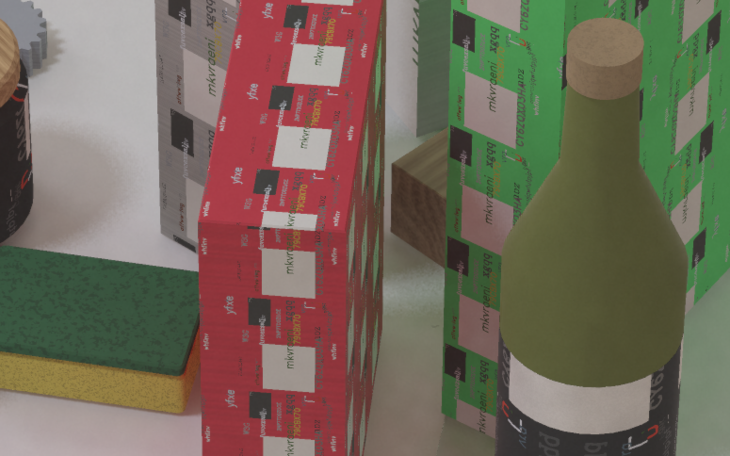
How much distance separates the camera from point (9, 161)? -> The z-distance from the camera to point (9, 161) is 2.37 meters.
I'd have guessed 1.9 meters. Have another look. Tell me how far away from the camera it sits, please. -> Point (9, 161) is at a depth of 2.37 meters.
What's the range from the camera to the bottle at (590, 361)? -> The distance from the camera to the bottle at (590, 361) is 2.11 meters.
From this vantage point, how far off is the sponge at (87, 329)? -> In camera coordinates, the sponge at (87, 329) has a depth of 2.32 meters.
